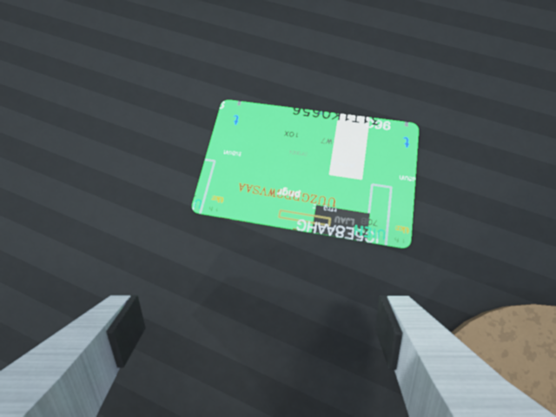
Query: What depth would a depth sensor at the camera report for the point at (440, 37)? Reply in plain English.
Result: Depth: 148 mm.
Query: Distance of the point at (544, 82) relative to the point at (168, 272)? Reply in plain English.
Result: Somewhere around 176 mm.
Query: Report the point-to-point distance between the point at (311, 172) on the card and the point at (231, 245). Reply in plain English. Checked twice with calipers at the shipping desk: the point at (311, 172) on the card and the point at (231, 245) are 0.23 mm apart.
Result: Roughly 43 mm. The 0.23 mm figure must have the wrong number or unit.
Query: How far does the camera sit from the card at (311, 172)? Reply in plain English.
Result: Looks like 130 mm.
